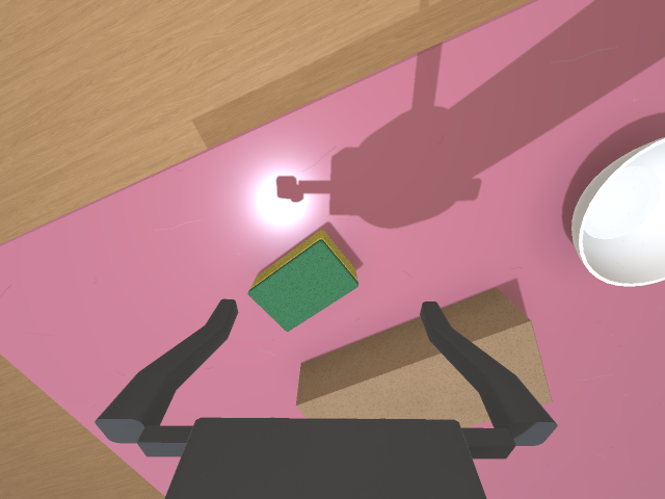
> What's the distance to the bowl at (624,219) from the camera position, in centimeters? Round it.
about 27 cm
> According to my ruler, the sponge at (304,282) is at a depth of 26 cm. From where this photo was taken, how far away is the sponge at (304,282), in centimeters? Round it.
26 cm
